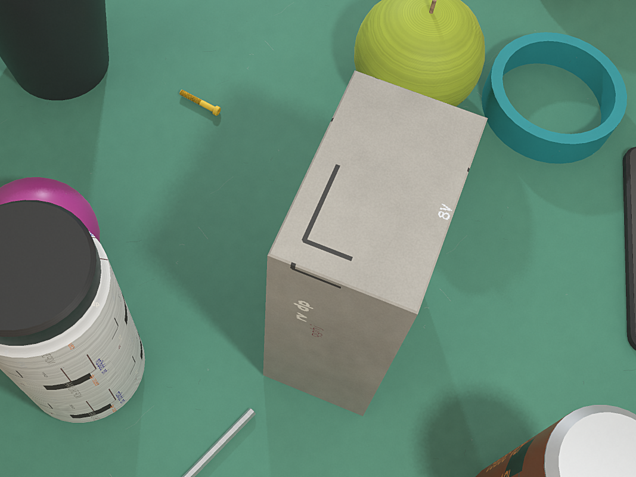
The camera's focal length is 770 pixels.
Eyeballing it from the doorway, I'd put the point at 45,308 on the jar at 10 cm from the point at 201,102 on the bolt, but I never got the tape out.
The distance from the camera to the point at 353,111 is 32 cm.
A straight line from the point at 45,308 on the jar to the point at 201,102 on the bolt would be 24 cm long.
